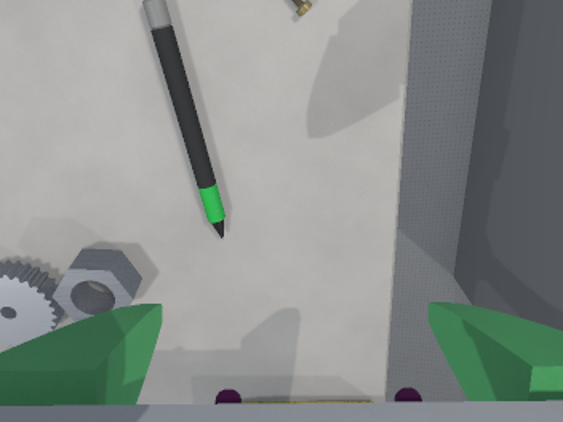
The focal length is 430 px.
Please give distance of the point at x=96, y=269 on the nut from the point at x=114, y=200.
1.5 inches
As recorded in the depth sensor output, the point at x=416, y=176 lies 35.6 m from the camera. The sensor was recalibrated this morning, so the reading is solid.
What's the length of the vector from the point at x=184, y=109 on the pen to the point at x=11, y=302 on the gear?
6.1 inches
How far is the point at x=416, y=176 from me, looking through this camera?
35.6 m can't be right. It looks like about 35.6 inches.
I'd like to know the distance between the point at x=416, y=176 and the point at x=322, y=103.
29.1 inches
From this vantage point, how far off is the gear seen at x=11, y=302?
9.7 inches
